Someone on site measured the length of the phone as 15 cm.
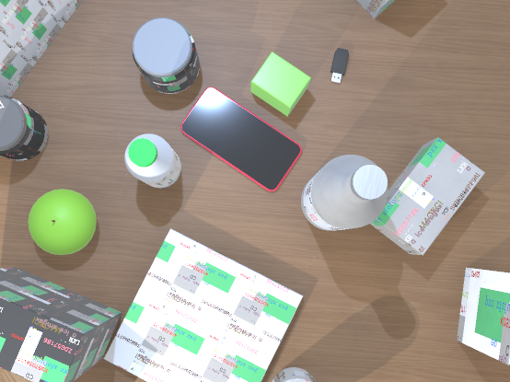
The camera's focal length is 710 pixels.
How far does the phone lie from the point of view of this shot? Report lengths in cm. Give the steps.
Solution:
True size = 15.0 cm (as stated)
Edges: (192, 106), (288, 170)
Size in the image = √((288 - 192)² + (170 - 106)²) = 115 px
Distance from the camera = focal length × true size / size in the image = 710 × 15.0 / 115 = 92.6 cm
